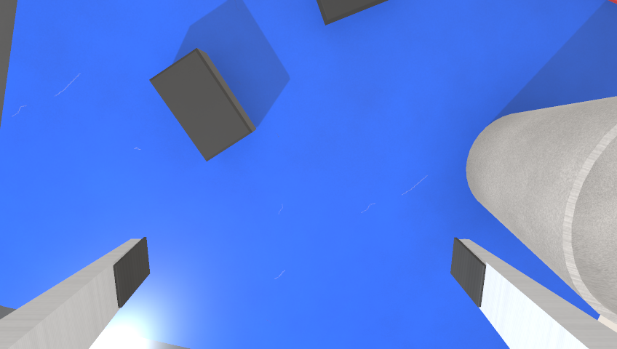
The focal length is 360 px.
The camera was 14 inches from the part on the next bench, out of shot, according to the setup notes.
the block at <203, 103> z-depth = 7 inches
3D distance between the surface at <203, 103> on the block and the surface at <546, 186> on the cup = 6 inches
